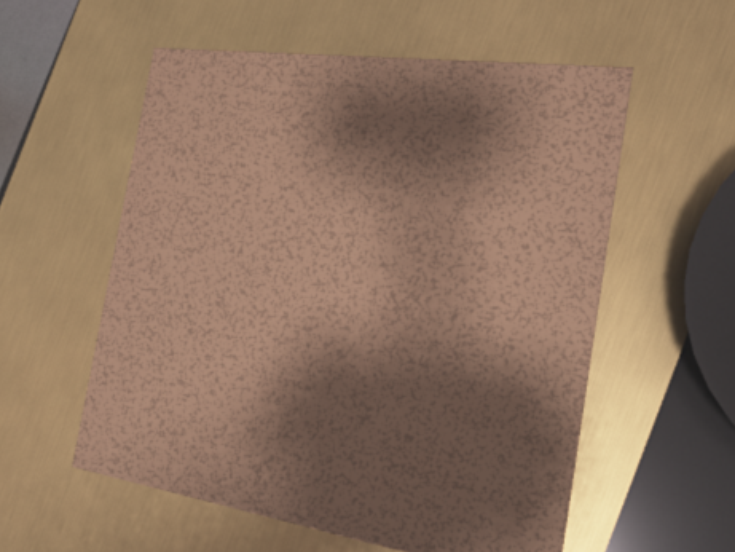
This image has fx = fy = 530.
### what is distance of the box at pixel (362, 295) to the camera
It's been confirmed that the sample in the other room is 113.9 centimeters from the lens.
21.3 centimeters

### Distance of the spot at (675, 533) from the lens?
19.6 centimeters

